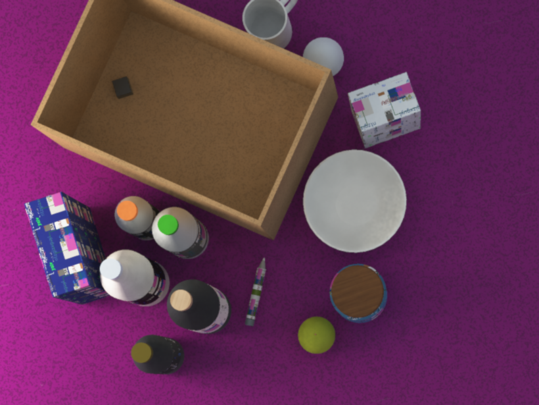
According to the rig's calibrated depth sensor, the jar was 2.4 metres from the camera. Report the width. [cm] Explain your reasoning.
Distance from the camera = 240.0 cm, as given
Edges: (330, 293), (386, 293)
Size in pixels = 386 - 330 = 56 px
Focal length ~ 1530 px
Real size = distance from the camera * size in pixels / focal length = 240.0 * 56 / 1530 = 8.8 cm
